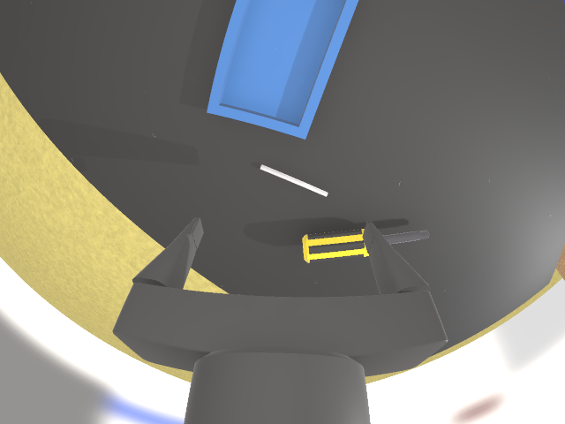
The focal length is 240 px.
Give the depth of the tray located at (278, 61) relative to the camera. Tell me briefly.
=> Its depth is about 13.6 cm.
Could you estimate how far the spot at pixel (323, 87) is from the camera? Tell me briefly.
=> It's roughly 13.9 cm from the lens.
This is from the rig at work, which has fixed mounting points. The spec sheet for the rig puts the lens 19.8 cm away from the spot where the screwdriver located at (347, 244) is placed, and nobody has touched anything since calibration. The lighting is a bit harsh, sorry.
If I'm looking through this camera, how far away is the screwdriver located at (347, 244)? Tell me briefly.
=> The camera is 19.8 cm from the screwdriver located at (347, 244).
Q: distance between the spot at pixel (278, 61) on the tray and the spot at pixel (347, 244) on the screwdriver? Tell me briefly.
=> 15.2 cm
